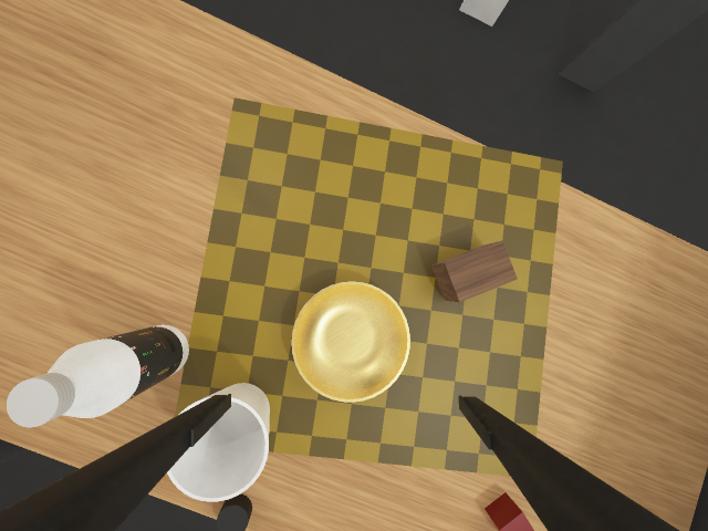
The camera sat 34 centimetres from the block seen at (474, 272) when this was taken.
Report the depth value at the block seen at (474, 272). 34 centimetres
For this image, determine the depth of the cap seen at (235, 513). Around 32.5 centimetres
